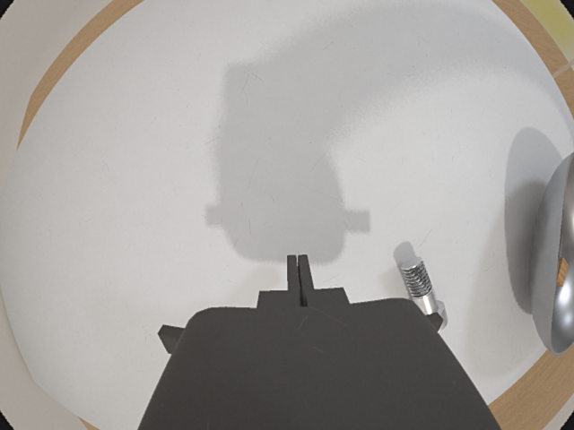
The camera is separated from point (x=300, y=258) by 11.3 cm.
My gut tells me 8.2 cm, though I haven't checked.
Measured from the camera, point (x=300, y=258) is 11.3 cm away.
